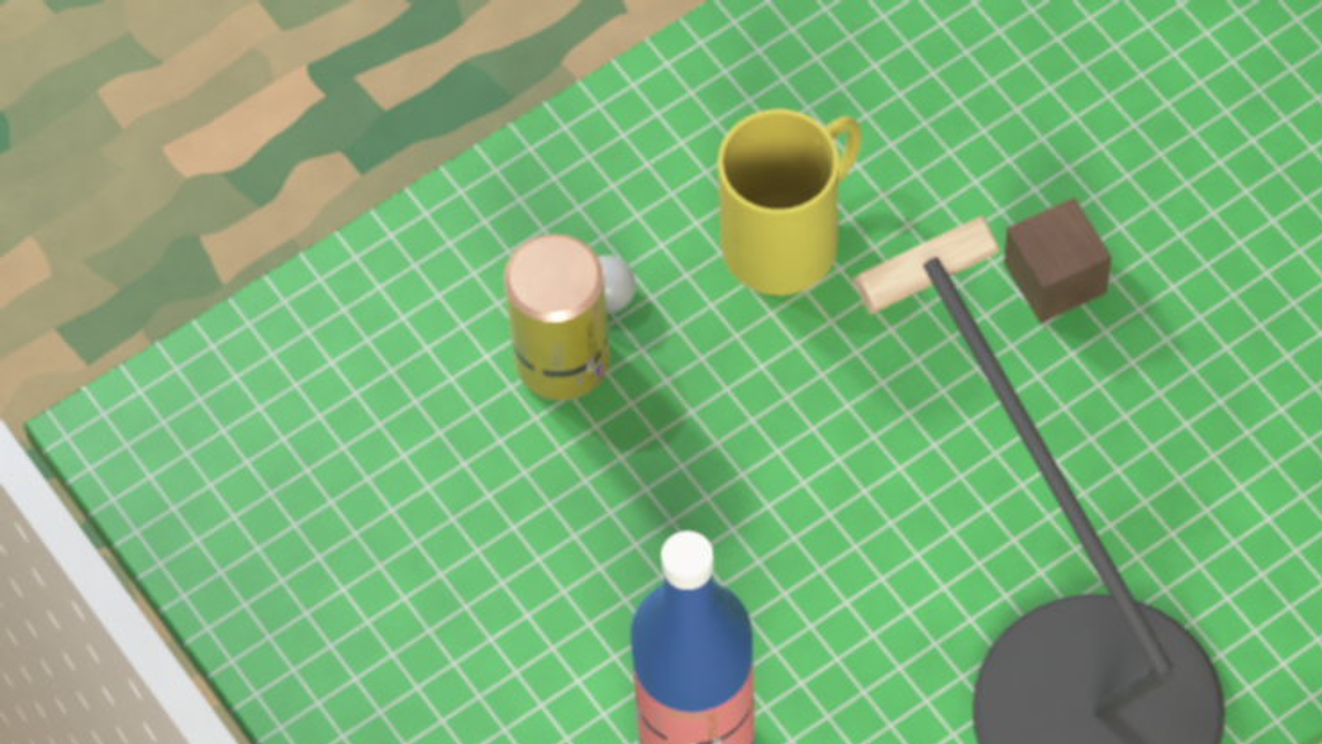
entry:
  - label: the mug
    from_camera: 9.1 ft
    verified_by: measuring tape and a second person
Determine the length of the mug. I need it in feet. It's 0.4 ft long.
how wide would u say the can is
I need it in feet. 0.2 ft wide.
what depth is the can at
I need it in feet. That's 8.6 ft.
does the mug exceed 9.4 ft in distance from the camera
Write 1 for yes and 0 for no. 0
